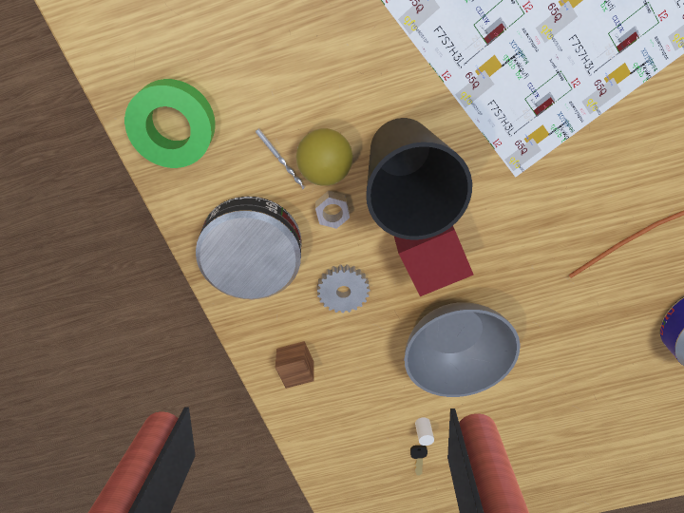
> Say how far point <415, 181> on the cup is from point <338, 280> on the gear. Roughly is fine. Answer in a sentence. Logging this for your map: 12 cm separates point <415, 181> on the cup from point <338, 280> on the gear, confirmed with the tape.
That's given as 12 cm.
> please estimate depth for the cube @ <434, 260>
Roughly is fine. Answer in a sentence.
The camera is 44 cm from the cube @ <434, 260>.
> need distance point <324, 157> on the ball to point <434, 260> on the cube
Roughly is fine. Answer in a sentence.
It comes to 13 cm.
